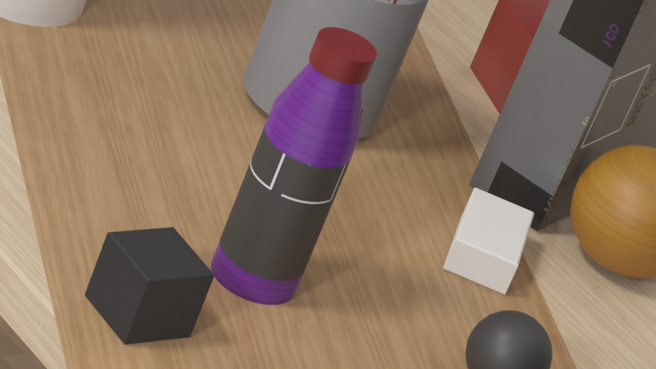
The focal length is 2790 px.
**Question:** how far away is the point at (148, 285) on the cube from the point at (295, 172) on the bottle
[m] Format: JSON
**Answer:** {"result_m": 0.1}

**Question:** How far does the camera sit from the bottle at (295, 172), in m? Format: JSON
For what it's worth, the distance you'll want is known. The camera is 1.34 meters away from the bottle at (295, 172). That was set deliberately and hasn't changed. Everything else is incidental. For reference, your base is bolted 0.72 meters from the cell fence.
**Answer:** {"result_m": 1.34}

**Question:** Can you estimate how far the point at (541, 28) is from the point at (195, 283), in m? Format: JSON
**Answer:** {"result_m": 0.29}

